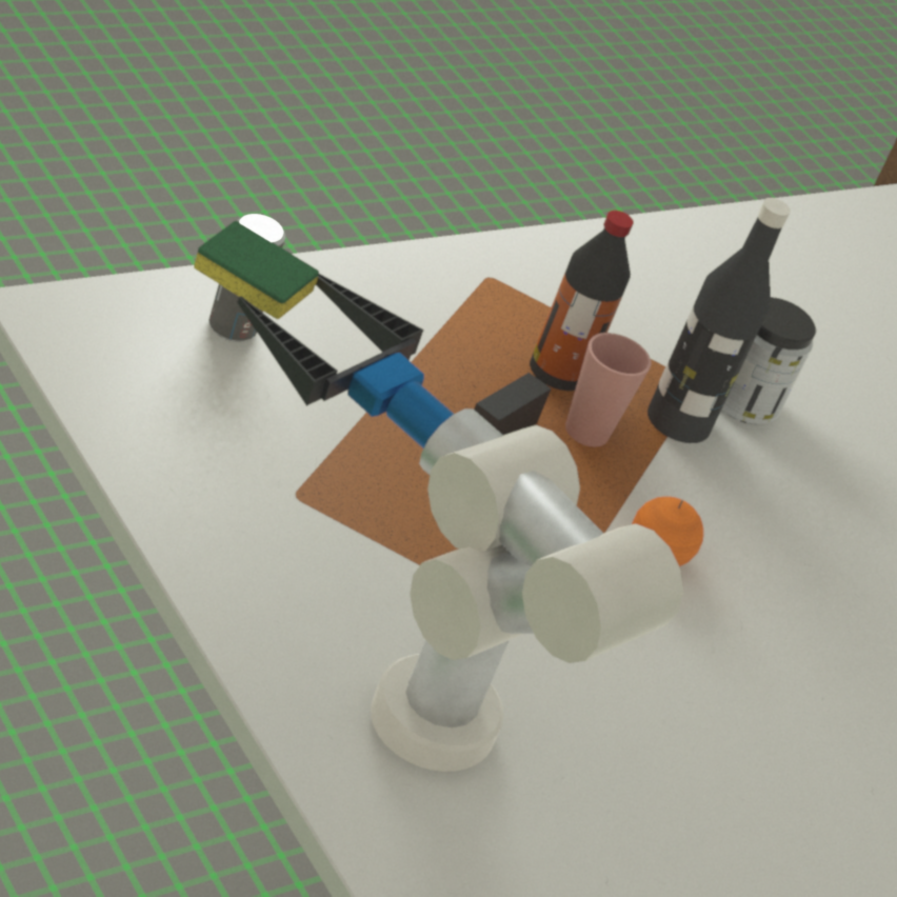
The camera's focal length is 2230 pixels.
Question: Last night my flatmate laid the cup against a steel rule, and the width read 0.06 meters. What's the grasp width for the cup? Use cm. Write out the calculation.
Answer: Real size = 6.0 cm (given)
No estimate is needed, so the answer is 6.0 cm.
